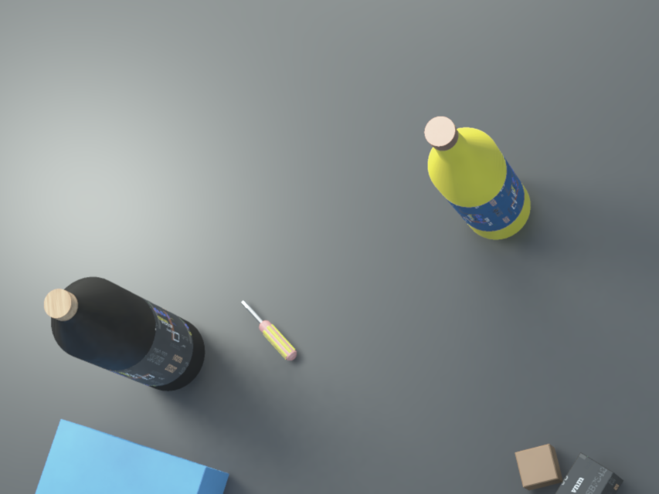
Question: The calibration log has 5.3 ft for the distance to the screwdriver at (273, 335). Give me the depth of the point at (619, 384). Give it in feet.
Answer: 5 ft

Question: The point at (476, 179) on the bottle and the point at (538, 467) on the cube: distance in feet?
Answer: 0.9 ft

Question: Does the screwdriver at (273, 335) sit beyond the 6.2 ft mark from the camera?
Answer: no

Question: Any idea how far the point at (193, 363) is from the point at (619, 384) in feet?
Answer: 1.3 ft

